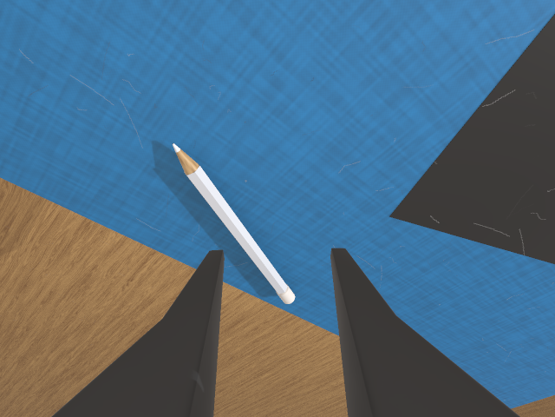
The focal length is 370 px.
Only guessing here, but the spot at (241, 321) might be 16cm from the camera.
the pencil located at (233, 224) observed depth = 19.2cm
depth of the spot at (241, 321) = 140cm
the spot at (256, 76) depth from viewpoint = 14.8cm
